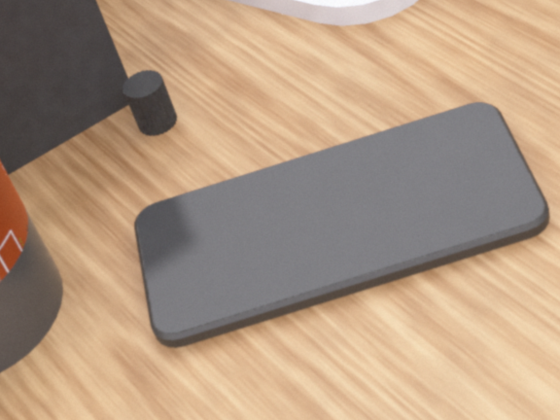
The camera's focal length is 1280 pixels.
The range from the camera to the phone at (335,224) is 20.1 inches.
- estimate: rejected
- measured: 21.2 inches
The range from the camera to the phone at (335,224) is 21.2 inches.
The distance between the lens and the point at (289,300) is 20.3 inches.
